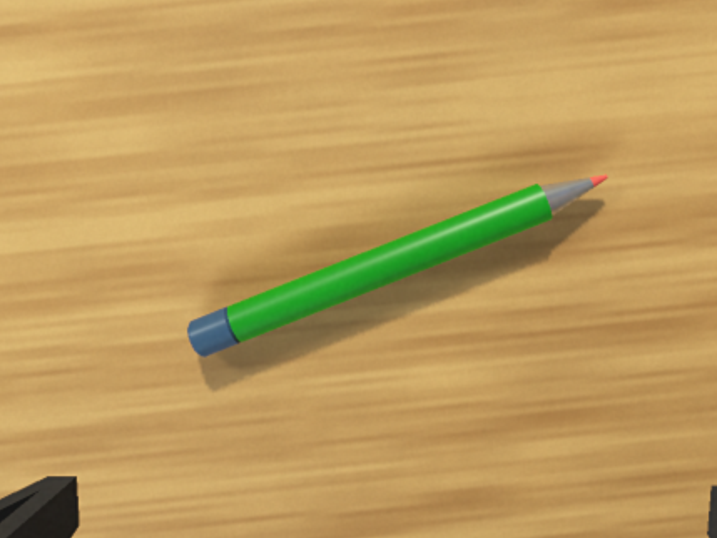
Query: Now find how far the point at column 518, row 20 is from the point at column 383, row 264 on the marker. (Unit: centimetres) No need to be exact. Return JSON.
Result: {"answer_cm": 8}
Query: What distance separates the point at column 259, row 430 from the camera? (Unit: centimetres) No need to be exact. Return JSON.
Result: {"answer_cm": 22}
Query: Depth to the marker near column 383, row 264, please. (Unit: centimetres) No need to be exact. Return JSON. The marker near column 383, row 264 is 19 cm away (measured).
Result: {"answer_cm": 19}
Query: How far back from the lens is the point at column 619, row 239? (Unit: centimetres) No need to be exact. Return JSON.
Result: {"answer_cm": 20}
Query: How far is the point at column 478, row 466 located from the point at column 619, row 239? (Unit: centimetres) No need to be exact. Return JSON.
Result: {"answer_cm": 8}
